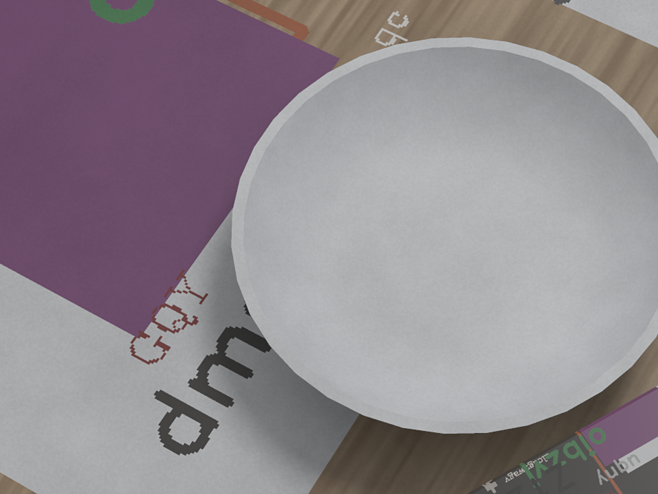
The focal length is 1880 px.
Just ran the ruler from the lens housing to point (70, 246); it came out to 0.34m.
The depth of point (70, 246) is 0.34m.
